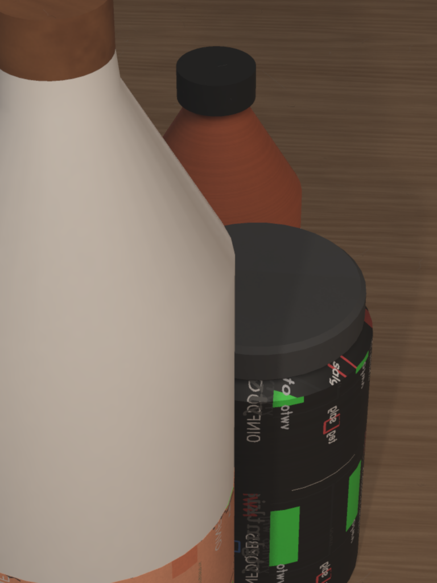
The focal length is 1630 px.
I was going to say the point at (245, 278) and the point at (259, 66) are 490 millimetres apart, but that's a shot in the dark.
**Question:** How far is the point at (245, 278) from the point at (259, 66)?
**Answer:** 420 millimetres

